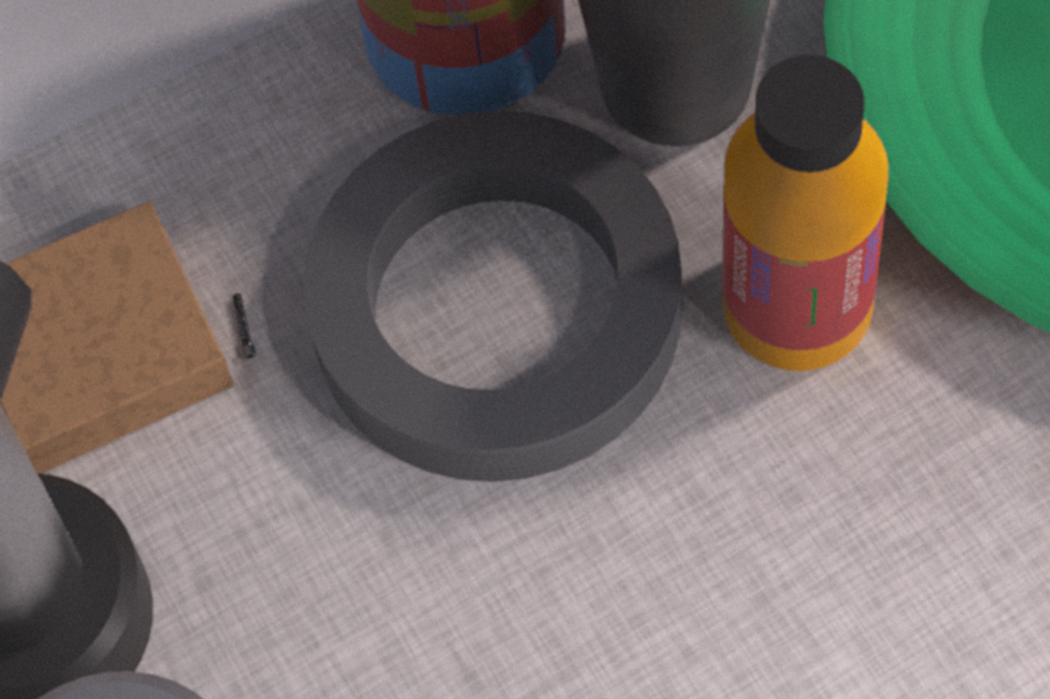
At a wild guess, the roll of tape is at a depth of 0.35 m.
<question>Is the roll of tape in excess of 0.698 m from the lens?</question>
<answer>Yes.</answer>
